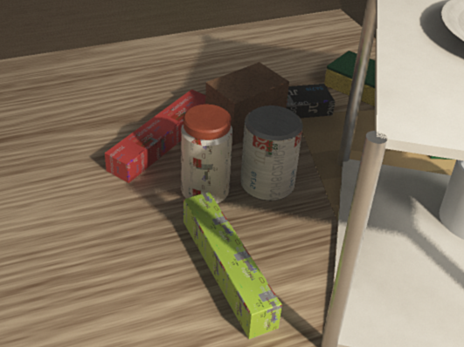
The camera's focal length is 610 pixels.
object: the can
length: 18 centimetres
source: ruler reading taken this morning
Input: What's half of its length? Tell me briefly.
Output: Going by the figure you gave, it's 9 centimetres.
